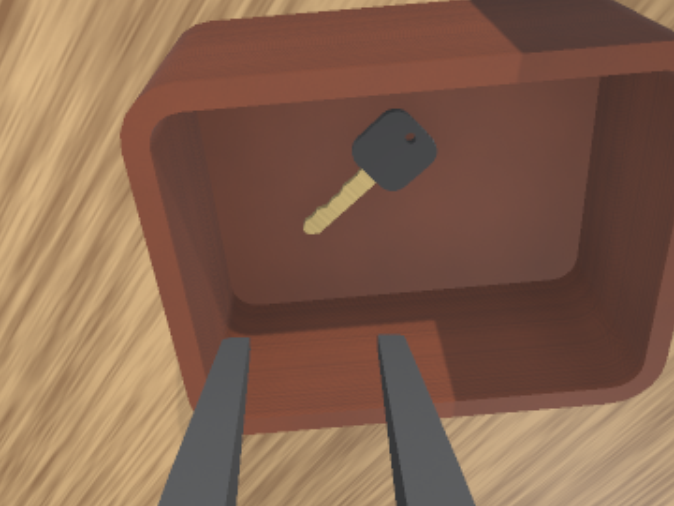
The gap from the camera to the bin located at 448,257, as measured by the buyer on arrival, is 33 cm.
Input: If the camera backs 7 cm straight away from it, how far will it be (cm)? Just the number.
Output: 40
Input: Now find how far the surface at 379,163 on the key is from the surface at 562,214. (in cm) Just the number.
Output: 9
